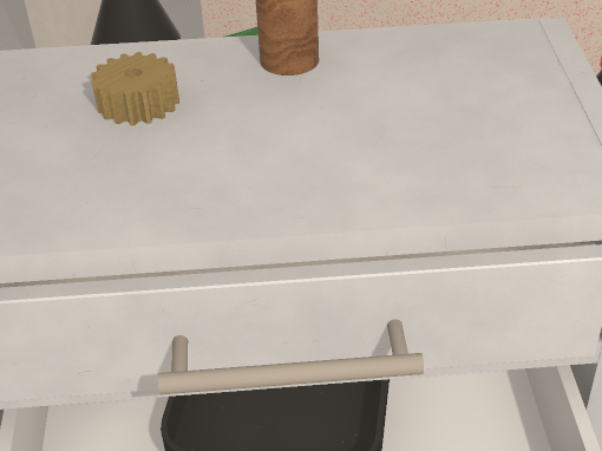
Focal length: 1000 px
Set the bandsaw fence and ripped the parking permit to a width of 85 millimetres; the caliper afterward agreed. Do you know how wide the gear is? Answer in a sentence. Edge to edge, the gear spans 46 millimetres.
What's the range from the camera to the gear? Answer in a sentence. Seen from the camera, the gear lies at a depth of 559 millimetres.
